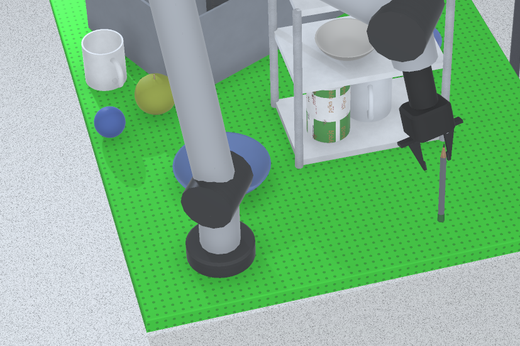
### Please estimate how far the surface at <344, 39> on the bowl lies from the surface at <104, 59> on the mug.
roughly 0.46 m

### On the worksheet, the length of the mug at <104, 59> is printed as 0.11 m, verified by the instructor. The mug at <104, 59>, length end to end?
0.11 m

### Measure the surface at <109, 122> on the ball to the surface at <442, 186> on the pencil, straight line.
roughly 0.7 m

